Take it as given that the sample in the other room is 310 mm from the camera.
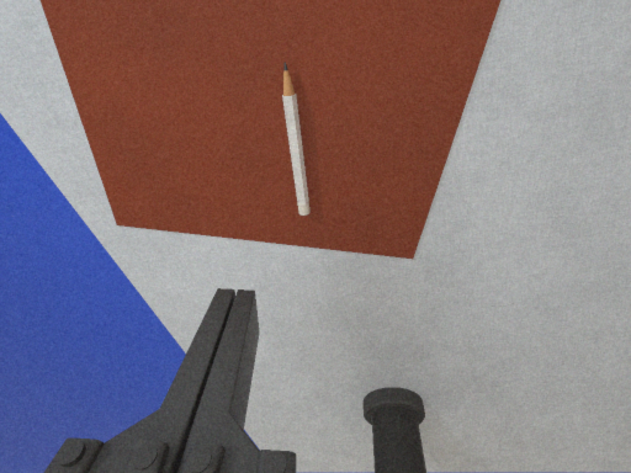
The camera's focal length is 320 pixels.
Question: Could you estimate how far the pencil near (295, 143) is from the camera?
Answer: 256 mm

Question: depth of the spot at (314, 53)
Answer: 227 mm

